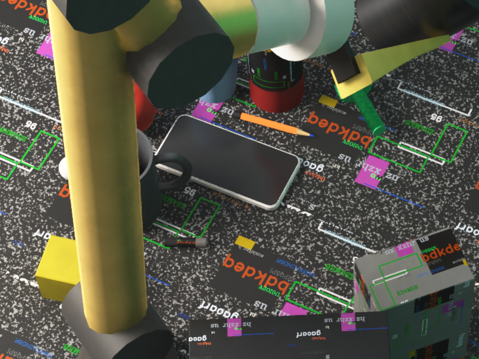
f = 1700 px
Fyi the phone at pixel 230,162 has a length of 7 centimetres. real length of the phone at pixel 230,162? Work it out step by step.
Actual span = 7.0 cm (as stated)
Answer: 7.0 cm
